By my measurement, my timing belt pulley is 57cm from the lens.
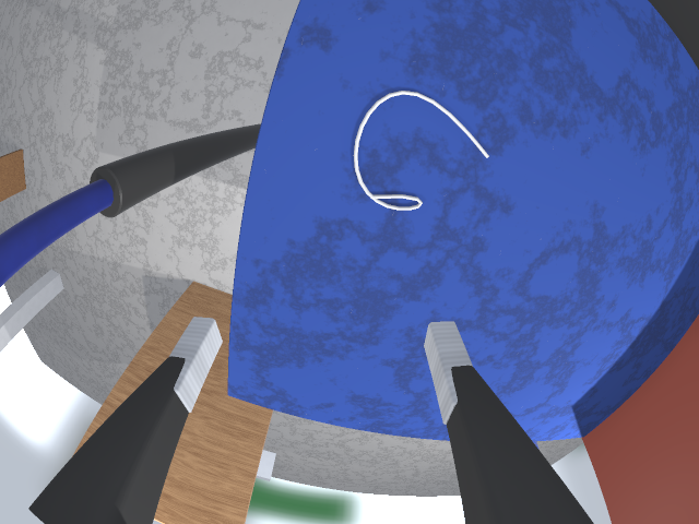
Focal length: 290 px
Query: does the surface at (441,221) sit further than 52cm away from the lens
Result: No
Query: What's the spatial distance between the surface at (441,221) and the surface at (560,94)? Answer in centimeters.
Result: ~24.9cm
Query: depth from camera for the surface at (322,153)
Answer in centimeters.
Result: The surface at (322,153) sits about 33.3cm away.
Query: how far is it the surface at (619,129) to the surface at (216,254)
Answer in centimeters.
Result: Somewhere around 169.2cm.
